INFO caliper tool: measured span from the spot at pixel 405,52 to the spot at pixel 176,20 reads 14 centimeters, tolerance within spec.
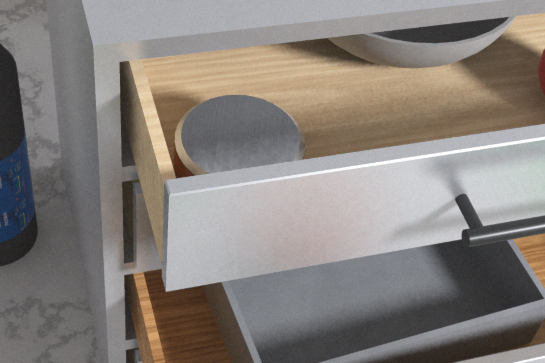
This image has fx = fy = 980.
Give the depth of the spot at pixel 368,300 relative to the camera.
69.1 centimeters
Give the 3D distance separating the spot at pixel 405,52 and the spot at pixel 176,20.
14 centimeters
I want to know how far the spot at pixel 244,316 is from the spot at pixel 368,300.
8.9 centimeters
